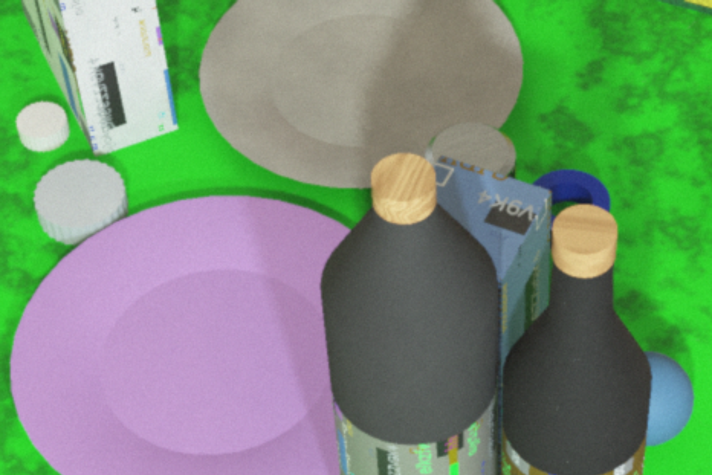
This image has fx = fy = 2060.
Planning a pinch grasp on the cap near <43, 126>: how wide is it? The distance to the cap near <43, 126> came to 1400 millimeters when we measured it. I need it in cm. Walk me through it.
Depth ≈ 140.0 cm, as given
Edges: (17, 126), (67, 126)
Size in the image = 67 - 17 = 50 px
Actual size = depth * size in the image / focal length = 140.0 * 50 / 2060 = 3.4 cm
